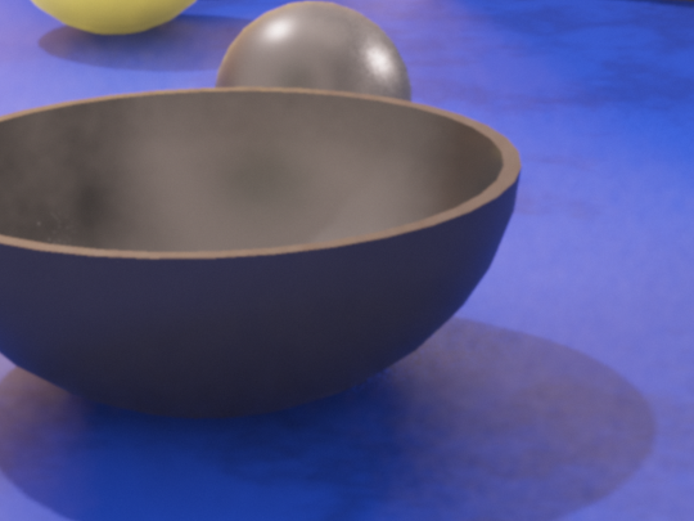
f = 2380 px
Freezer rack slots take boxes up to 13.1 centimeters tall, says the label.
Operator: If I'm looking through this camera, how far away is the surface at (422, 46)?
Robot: The surface at (422, 46) sits about 65.7 centimeters away.
